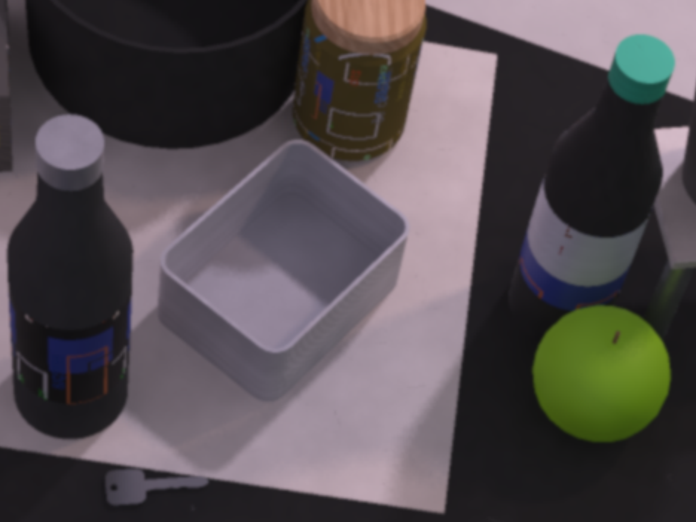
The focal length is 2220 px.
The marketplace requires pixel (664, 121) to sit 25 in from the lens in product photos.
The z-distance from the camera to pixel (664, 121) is 53.2 in.
